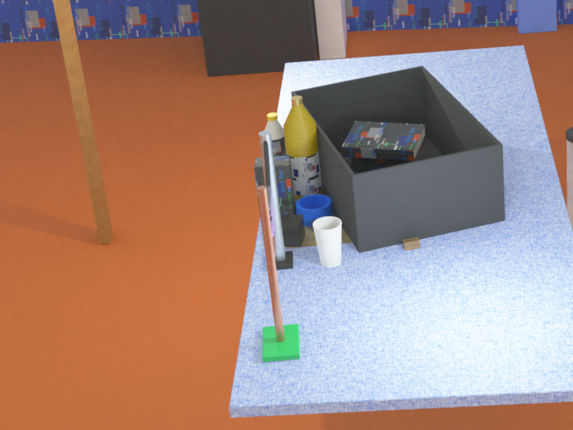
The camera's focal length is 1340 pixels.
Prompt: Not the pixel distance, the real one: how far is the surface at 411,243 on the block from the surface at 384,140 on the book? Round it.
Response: 40 cm

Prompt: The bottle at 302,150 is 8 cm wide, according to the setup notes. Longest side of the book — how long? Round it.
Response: 20 cm

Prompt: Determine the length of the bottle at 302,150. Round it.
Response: 26 cm

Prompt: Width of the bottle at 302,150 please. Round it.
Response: 8 cm

